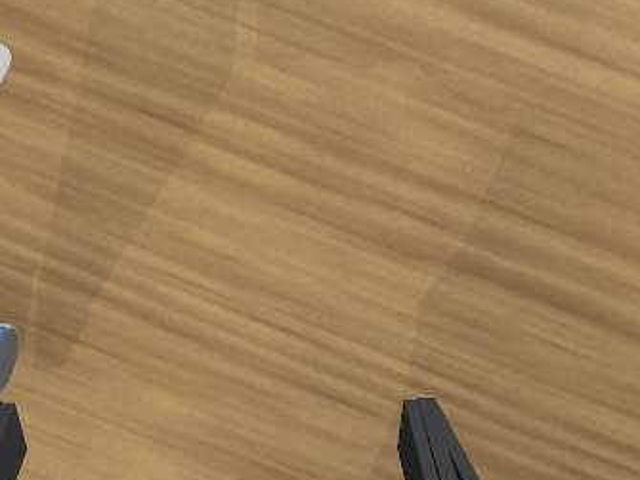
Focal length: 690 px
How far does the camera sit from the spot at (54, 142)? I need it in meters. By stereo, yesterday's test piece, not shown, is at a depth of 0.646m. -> 0.132
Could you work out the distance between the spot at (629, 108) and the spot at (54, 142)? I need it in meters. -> 0.111
